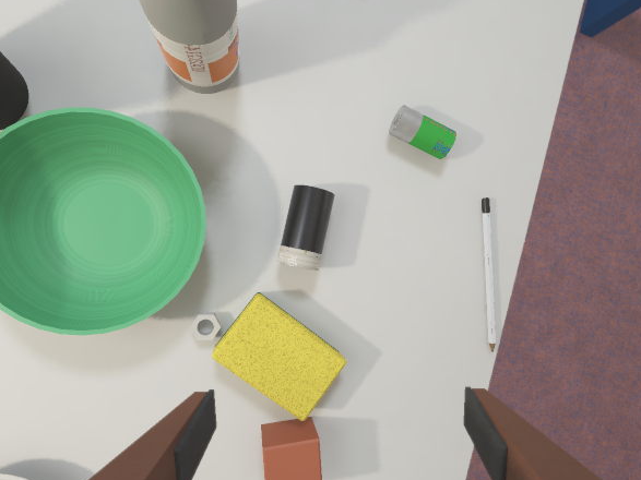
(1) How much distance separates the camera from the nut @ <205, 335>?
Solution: Roughly 30.4 centimetres
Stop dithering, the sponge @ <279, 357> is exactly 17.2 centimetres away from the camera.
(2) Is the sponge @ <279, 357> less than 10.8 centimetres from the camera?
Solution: Nope
